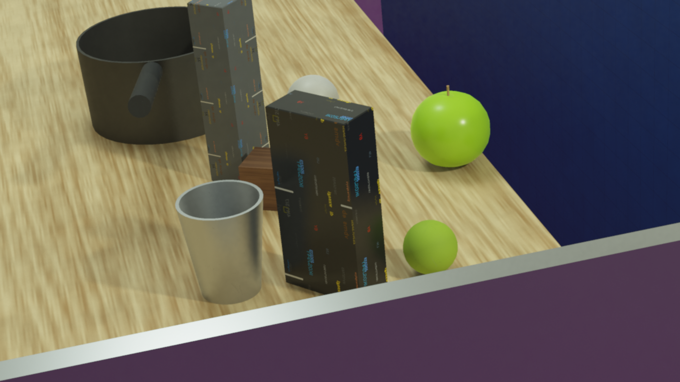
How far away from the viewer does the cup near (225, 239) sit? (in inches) 48.1
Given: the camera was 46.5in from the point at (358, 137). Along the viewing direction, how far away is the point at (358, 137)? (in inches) 46.5
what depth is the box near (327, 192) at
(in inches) 47.4
